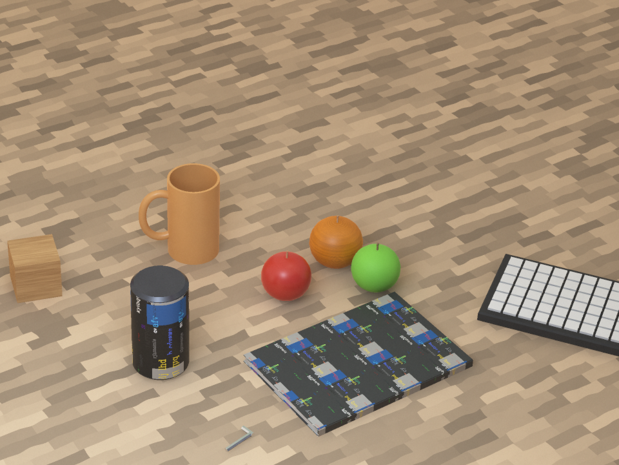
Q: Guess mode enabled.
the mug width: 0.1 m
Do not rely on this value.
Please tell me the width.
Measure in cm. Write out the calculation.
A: Depth ~ 213.3 cm
Endpoints: (138, 214), (219, 214)
Apparent size = 219 - 138 = 81 px
Focal length ~ 1720 px
Real size = depth * apparent size / focal length = 213.3 * 81 / 1720 = 10.0 cm
